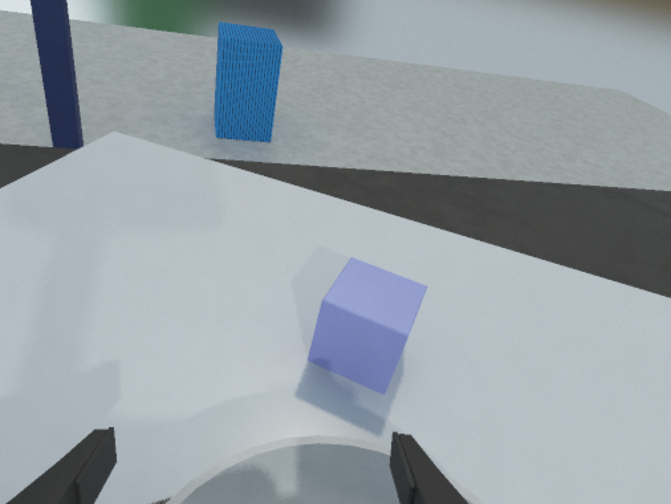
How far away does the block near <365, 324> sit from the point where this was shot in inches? 8.1 inches.
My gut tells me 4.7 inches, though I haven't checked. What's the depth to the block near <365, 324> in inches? 8.1 inches.
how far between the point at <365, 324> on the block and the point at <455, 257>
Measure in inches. 5.8 inches.
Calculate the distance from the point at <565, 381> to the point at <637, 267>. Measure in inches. 6.6 inches.
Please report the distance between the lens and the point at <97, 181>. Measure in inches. 12.7 inches.
